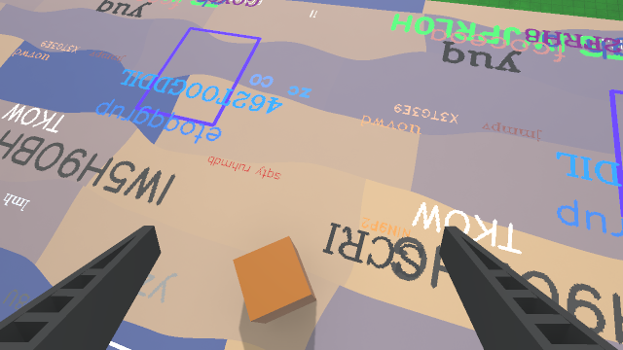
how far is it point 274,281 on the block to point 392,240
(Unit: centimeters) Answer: 6.9 cm.
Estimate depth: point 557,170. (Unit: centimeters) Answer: 18.2 cm.
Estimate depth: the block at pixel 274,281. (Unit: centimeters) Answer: 14.2 cm.
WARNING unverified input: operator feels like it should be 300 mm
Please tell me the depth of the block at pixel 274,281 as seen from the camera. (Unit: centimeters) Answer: 14.2 cm.
